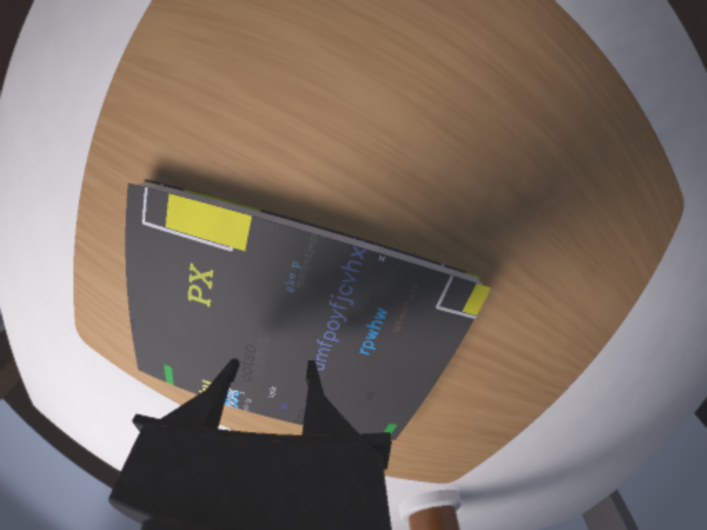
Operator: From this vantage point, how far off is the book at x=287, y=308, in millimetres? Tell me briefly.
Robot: Roughly 159 mm.
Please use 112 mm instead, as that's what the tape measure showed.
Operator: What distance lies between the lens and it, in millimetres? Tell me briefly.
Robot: 112 mm from the camera.
